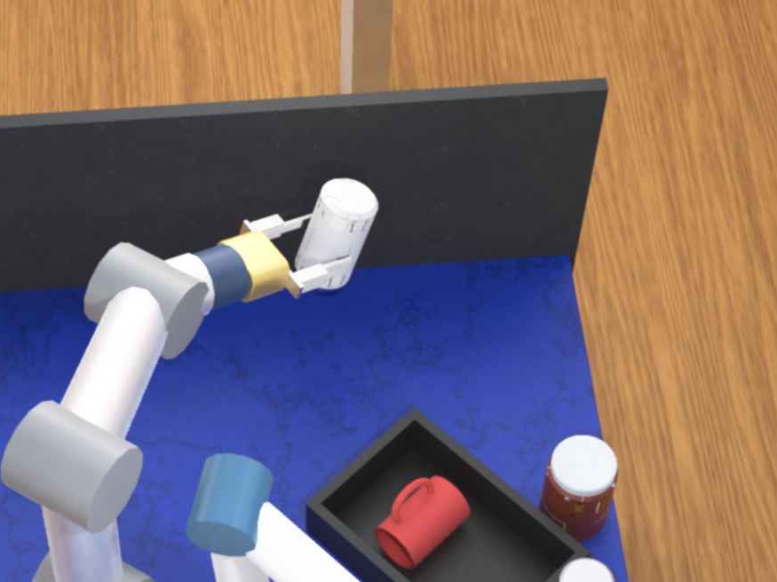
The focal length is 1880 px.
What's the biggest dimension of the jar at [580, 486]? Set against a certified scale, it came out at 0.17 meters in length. 0.17 meters, as you mentioned.
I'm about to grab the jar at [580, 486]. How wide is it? 0.11 meters
